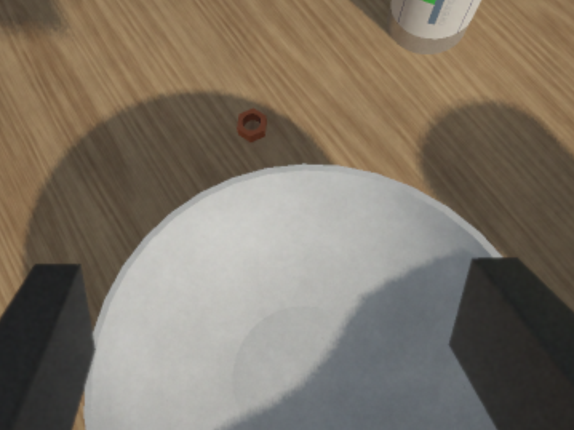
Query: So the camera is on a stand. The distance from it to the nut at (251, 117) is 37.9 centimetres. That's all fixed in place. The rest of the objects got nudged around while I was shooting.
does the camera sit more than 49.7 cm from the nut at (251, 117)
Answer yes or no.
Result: No
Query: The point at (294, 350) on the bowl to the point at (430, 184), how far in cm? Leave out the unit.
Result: 14.7
